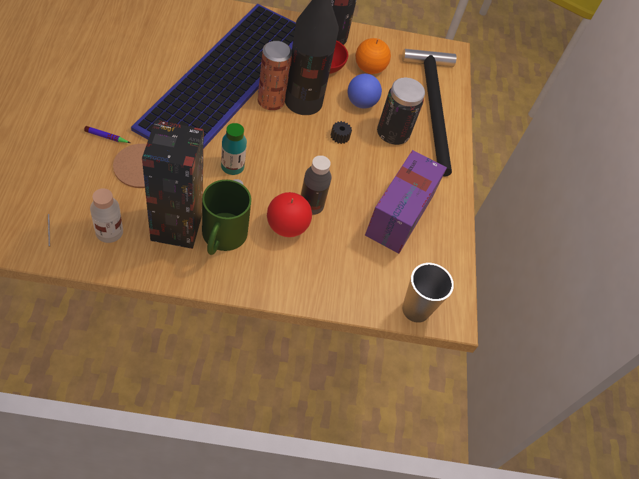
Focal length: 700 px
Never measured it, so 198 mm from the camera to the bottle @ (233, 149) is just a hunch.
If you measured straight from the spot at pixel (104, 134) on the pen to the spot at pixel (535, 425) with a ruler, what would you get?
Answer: Somewhere around 1007 mm.
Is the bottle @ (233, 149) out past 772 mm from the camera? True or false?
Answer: true
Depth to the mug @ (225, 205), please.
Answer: The depth is 1179 mm.
